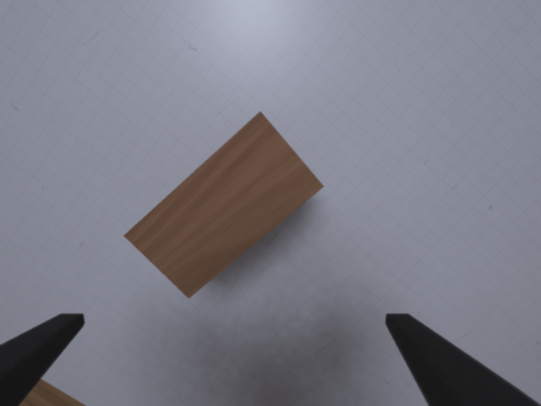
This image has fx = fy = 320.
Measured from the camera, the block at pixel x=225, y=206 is 14.3 cm away.
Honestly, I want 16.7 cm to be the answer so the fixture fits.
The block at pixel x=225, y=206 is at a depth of 14.3 cm.
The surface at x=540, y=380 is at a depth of 24.4 cm.
